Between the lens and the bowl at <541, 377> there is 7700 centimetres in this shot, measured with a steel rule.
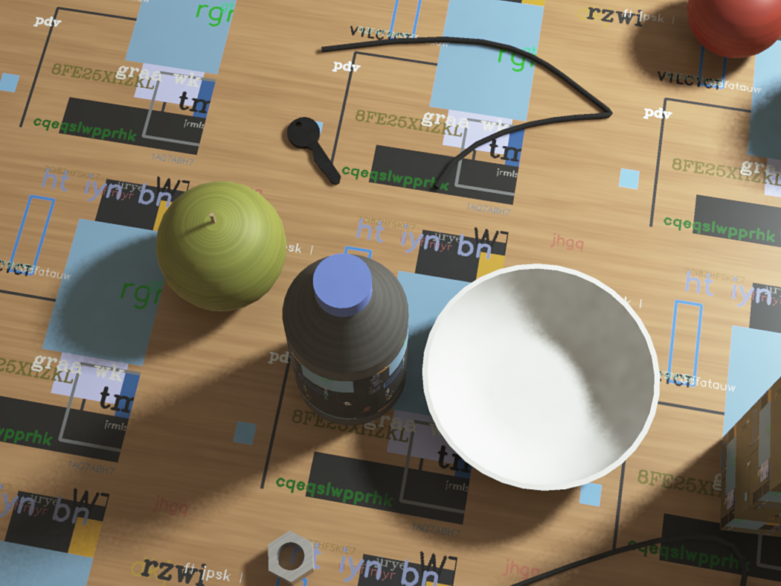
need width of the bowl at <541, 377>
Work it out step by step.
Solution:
7700 centimetres can't be right, so I'll go by the picture.
Distance from the camera ≈ 75.6 cm
Opposite edges: (458, 293), (624, 460)
Apparent size = √((624 - 458)² + (460 - 293)²) = 235 px
Focal length ≈ 1280 px
True size = distance from the camera × apparent size / focal length = 75.6 × 235 / 1280 = 13.9 cm
